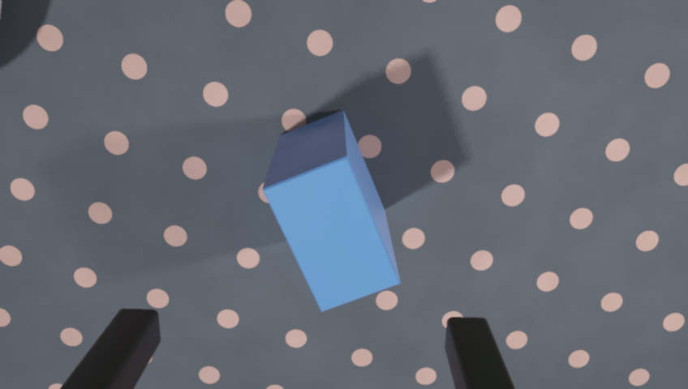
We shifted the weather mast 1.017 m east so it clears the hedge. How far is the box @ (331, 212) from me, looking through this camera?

Approx. 0.269 m

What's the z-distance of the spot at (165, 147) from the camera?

Approx. 0.354 m

